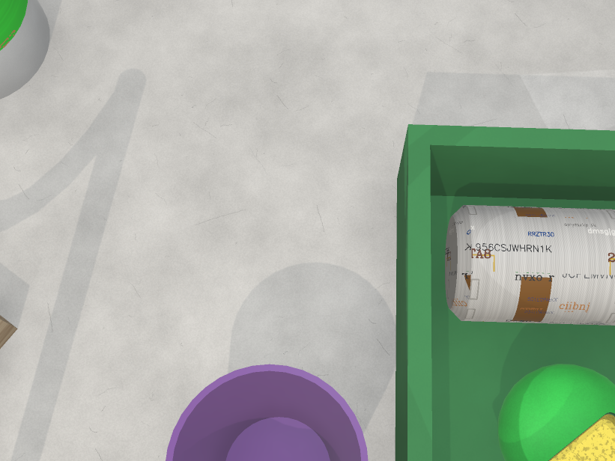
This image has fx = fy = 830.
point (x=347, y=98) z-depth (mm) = 502
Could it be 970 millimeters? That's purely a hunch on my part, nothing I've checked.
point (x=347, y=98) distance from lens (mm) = 502
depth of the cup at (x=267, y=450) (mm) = 436
